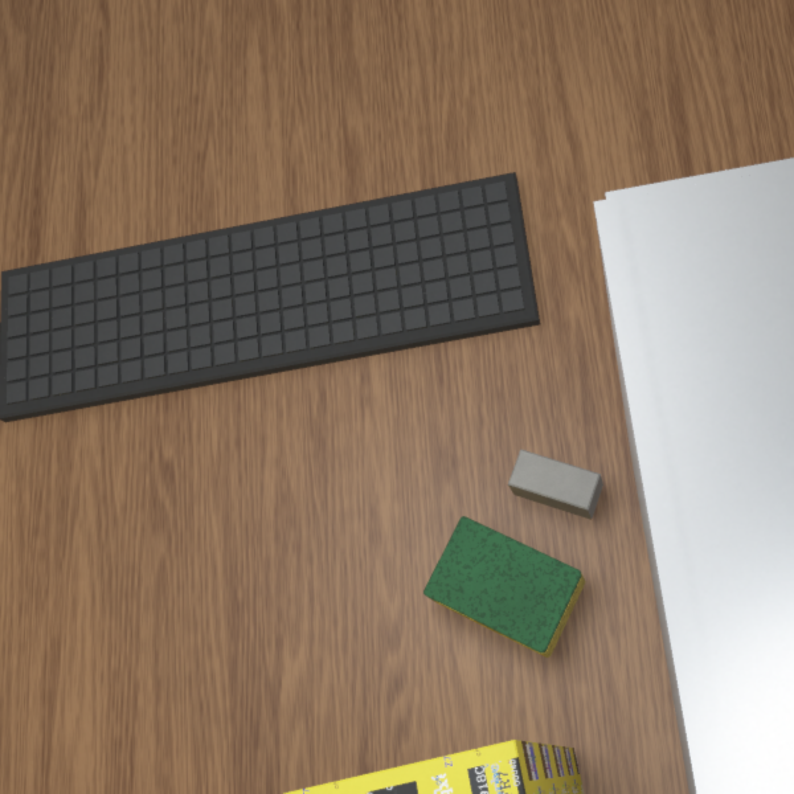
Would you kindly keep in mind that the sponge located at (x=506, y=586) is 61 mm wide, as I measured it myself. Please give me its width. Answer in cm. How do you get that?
Actual size = 6.1 cm (given)
So the width is 6.1 cm.
